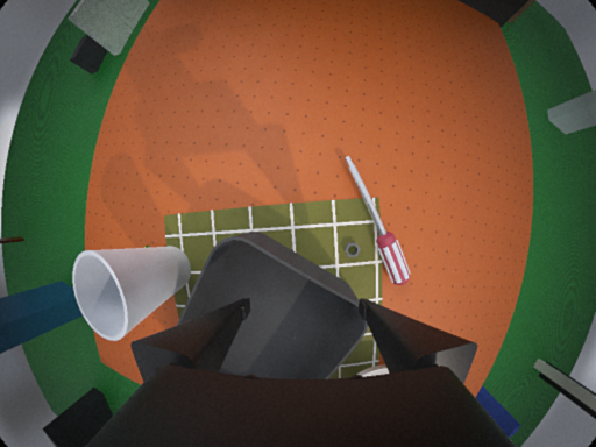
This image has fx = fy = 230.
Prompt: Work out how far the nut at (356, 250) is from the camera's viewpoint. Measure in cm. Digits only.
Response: 20.9

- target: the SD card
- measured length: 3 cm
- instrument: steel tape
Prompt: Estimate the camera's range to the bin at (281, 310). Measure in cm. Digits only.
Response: 21.5

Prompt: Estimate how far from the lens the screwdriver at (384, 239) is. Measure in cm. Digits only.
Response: 19.4

